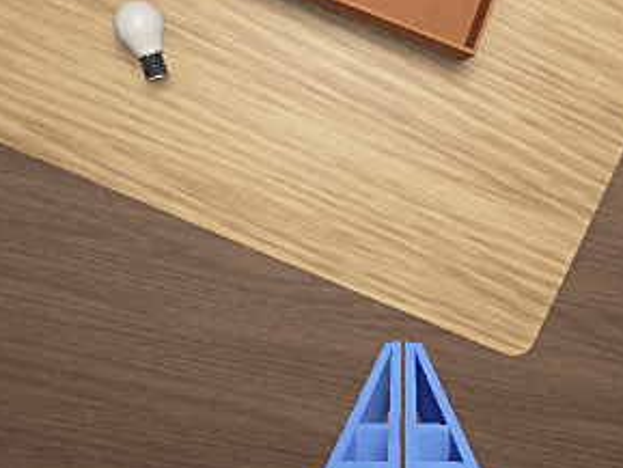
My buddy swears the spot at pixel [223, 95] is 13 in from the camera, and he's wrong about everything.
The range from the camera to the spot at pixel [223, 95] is 17.6 in.
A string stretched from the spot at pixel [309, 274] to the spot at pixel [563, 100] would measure 7.4 in.
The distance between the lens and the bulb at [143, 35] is 16.5 in.
